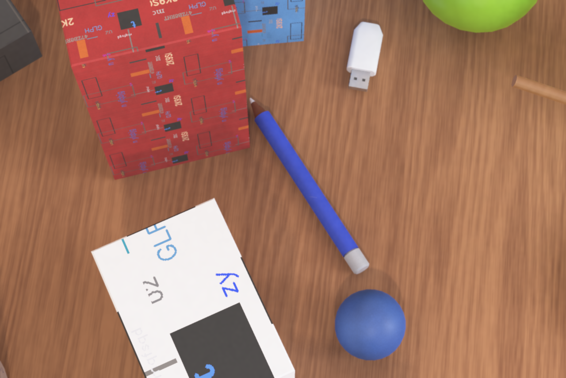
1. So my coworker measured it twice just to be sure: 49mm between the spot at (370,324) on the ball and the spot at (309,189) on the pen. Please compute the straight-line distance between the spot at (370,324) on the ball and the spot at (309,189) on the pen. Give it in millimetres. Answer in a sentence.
The segment joining the spot at (370,324) on the ball and the spot at (309,189) on the pen has a length of 49mm.
